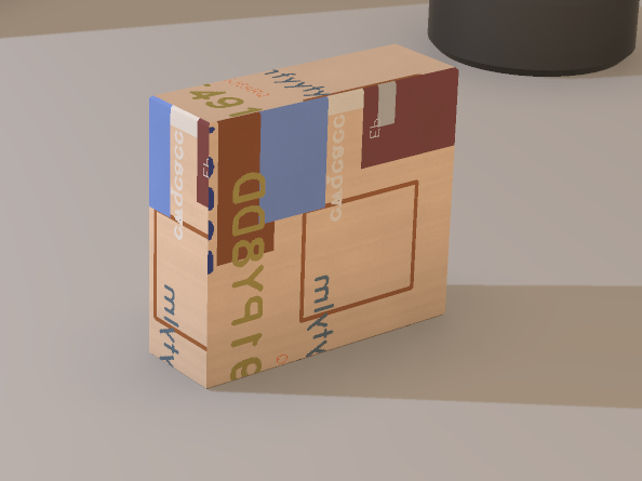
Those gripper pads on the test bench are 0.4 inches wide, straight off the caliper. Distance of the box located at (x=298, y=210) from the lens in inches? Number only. 23.5
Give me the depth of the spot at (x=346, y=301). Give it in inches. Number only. 24.5
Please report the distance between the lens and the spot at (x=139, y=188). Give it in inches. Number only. 29.1
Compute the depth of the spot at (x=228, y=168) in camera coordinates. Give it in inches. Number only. 22.7
